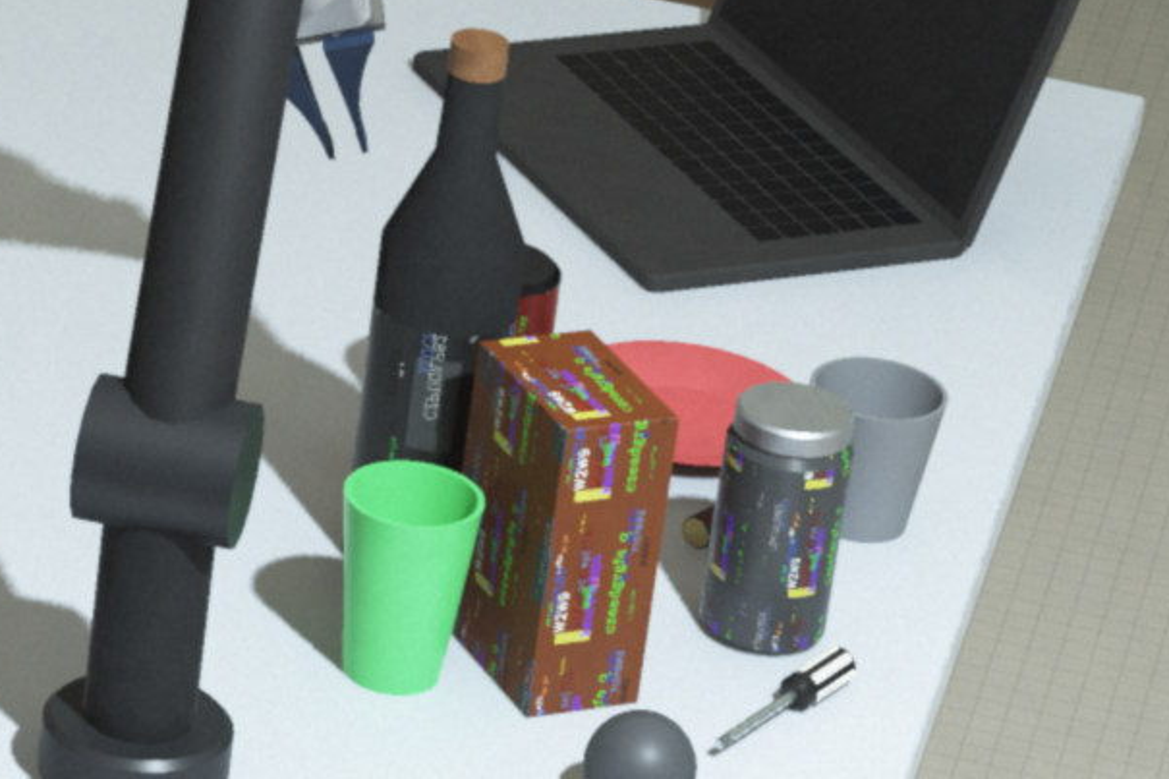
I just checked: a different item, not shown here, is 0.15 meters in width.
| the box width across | 0.09 meters |
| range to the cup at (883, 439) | 3.45 meters |
